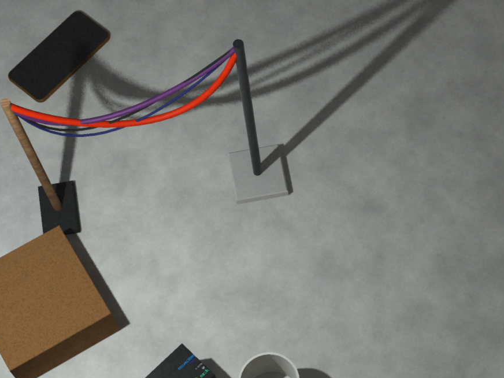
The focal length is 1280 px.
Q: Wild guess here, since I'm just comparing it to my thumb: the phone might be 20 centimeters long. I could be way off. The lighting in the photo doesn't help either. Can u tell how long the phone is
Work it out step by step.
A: Distance from the camera ~ 197.5 cm
Edges: (22, 90), (94, 22)
Span in pixels = sqrt((94 - 22)**2 + (90 - 22)**2) = 99 px
True span = distance from the camera * span in pixels / focal length = 197.5 * 99 / 1280 = 15.3 cm
